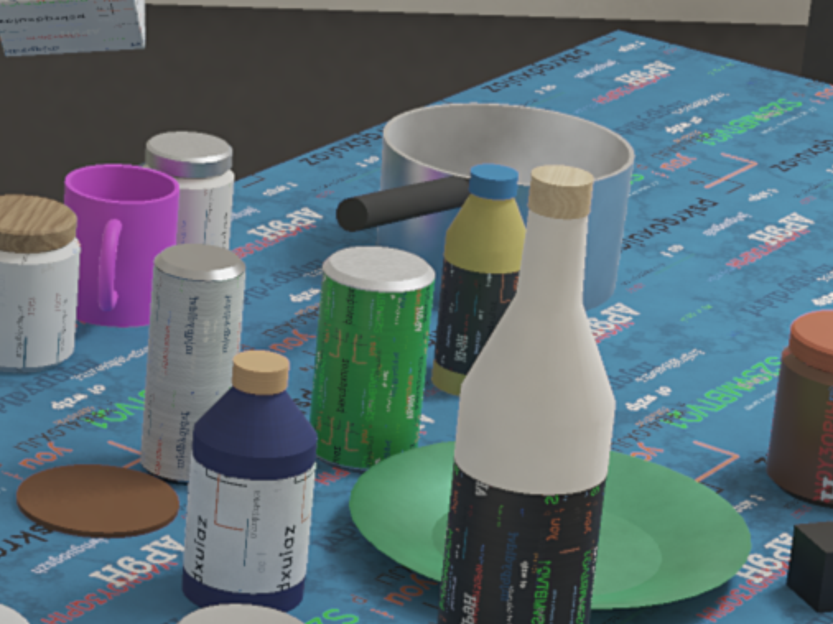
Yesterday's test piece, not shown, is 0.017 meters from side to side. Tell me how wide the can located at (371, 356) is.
~0.07 meters
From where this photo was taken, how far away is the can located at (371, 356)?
~2.09 meters
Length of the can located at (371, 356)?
~0.13 meters
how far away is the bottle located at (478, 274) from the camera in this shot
~2.21 meters
